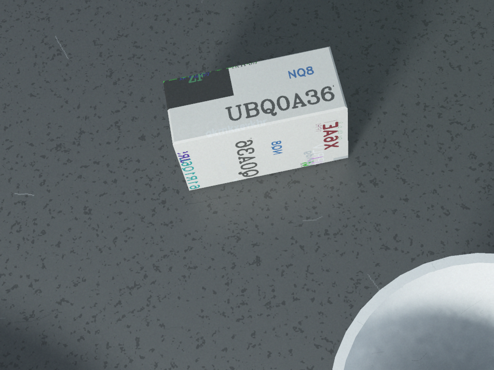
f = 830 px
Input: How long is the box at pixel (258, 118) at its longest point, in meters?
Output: roughly 0.07 meters
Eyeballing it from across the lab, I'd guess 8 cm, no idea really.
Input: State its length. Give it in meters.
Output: roughly 0.07 meters
